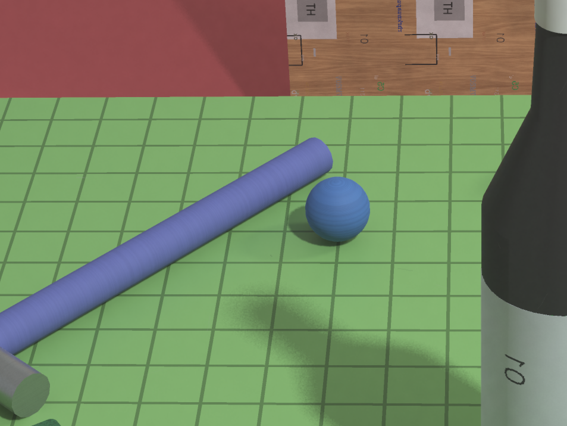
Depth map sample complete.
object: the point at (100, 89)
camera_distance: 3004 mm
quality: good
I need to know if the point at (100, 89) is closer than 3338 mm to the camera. yes
